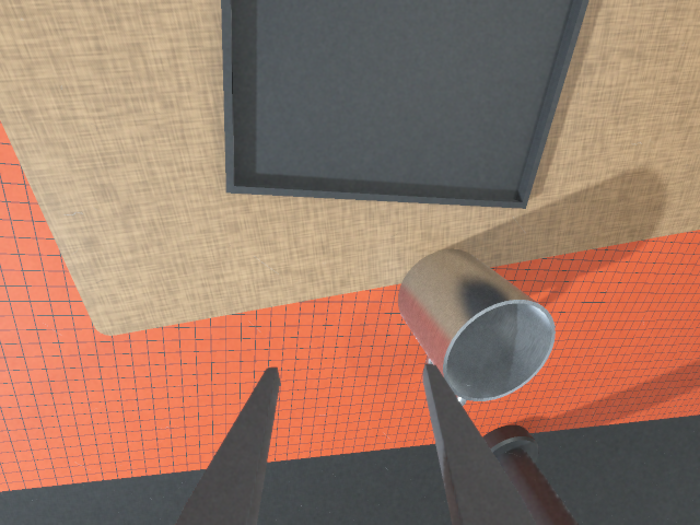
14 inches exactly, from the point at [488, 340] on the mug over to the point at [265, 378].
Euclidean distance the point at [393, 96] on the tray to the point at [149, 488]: 100 inches
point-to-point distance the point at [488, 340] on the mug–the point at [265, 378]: 14 inches
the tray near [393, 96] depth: 14 inches
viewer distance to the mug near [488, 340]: 17 inches
